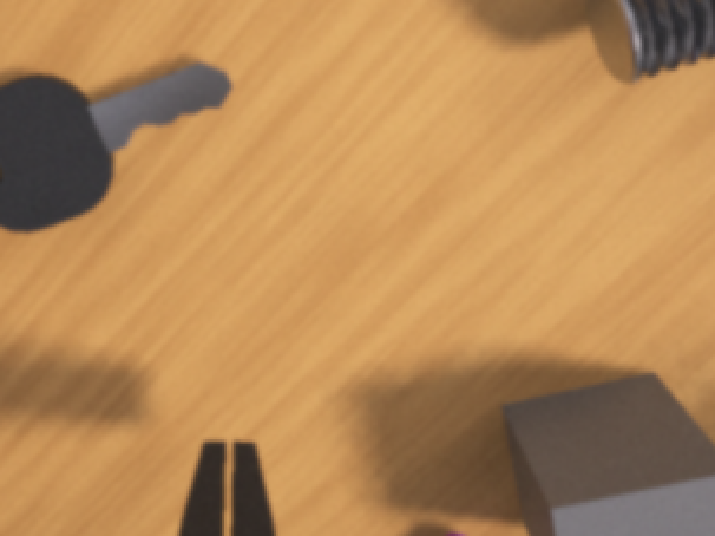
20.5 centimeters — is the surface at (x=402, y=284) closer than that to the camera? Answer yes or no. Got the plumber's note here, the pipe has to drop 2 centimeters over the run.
Yes

